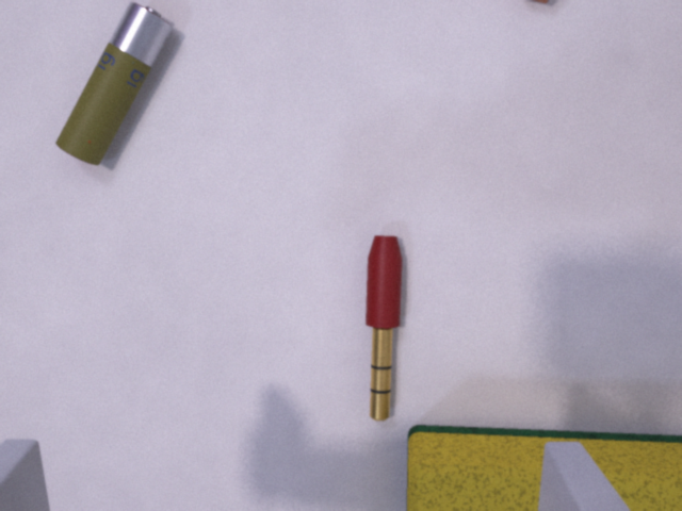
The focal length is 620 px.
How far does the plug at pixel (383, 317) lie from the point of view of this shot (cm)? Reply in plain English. The camera is 18.9 centimeters from the plug at pixel (383, 317).
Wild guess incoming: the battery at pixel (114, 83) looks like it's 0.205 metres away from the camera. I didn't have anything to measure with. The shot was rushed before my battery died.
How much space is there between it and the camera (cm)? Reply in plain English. Maybe 18.9 centimeters.
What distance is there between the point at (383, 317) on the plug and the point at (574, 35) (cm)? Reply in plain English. Around 10.3 centimeters, point to point.
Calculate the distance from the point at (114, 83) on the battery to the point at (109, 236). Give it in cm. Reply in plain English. It comes to 5 centimeters.
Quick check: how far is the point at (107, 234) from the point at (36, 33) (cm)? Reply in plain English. Roughly 6.9 centimeters in a straight line.
